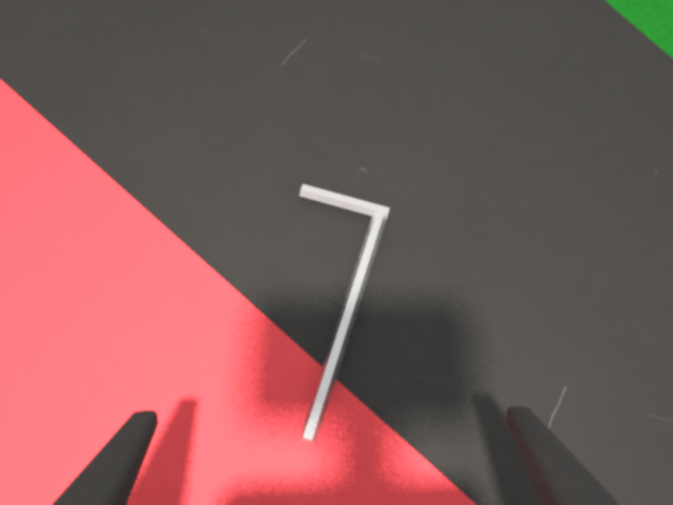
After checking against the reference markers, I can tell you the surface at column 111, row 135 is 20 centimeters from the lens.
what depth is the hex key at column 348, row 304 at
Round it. approx. 17 centimeters
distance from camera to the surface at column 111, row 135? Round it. 20 centimeters
